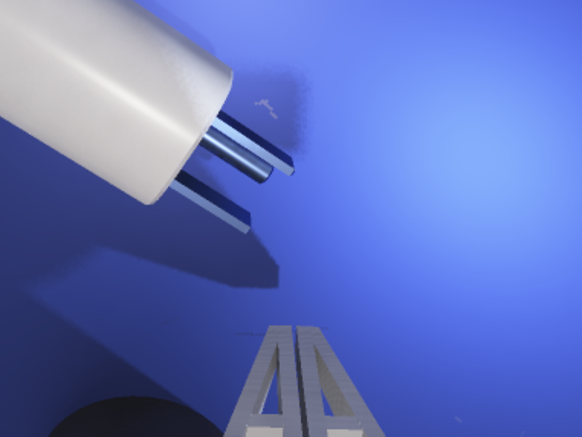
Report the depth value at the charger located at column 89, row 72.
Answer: 87 mm.
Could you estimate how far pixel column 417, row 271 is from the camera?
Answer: 138 mm.
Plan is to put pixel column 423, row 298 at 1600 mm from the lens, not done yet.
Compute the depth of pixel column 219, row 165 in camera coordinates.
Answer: 124 mm.
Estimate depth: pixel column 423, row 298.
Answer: 140 mm.
